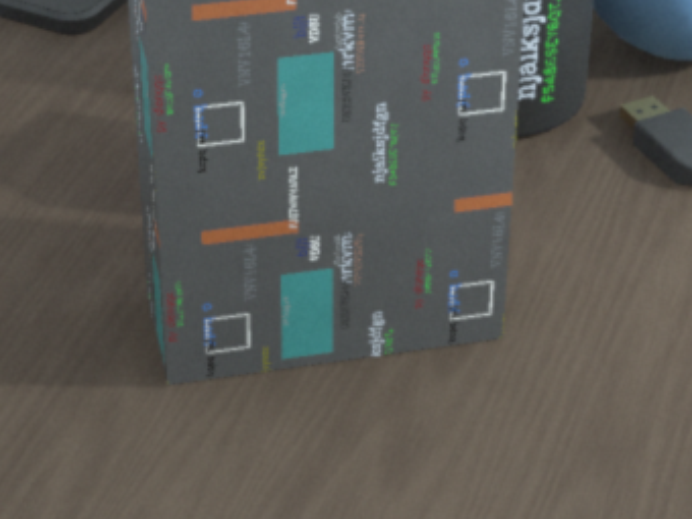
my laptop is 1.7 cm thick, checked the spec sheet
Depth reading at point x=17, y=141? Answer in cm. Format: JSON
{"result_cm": 62.8}
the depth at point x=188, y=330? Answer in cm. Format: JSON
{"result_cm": 53}
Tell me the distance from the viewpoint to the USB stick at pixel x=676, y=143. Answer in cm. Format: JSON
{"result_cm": 61.3}
